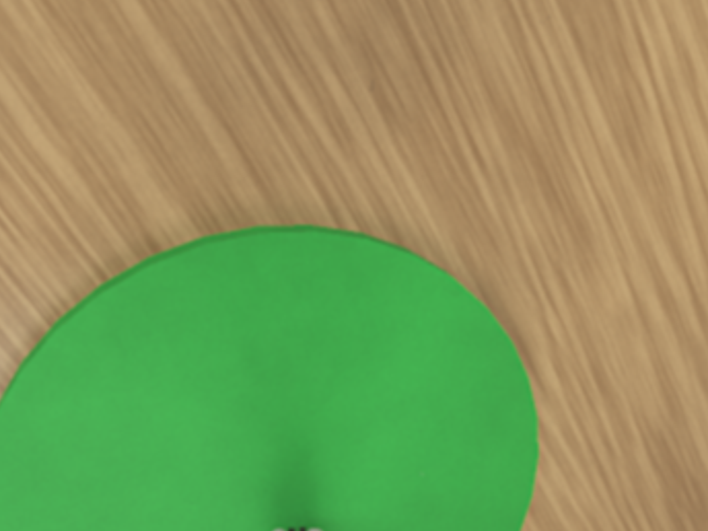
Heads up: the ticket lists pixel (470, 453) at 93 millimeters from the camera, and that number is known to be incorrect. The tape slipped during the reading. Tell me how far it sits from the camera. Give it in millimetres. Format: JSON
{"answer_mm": 163}
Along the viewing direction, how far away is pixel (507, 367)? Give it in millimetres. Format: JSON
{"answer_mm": 159}
